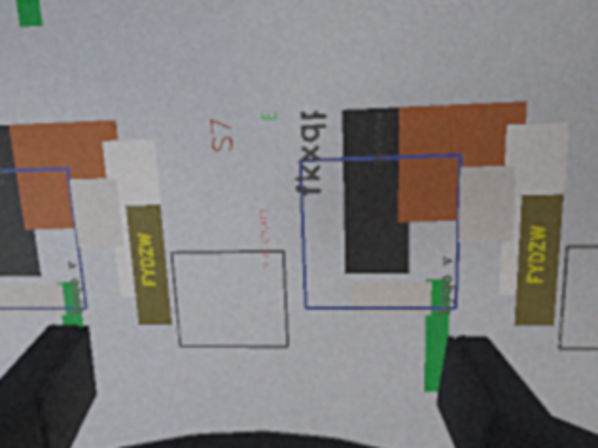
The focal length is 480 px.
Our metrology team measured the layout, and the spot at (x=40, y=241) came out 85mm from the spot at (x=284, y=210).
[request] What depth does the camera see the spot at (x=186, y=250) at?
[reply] About 159mm
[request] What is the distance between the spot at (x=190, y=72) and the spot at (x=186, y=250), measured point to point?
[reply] About 58mm
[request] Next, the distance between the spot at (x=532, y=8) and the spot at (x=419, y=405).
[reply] About 130mm
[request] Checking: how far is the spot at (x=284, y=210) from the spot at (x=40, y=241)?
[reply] 85mm
